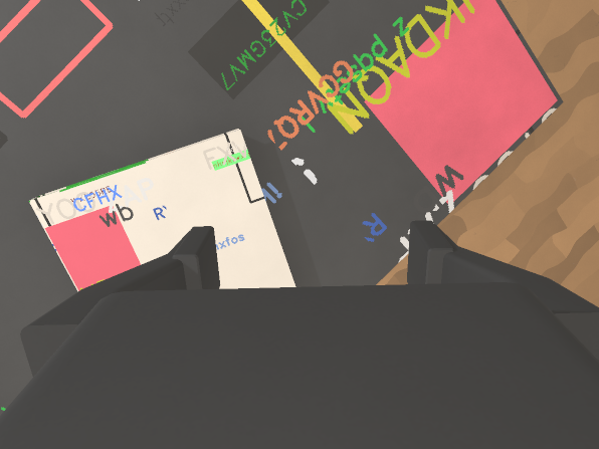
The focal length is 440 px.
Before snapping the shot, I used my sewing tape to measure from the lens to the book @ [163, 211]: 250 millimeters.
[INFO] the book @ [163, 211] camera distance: 250 millimeters
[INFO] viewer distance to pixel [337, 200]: 284 millimeters
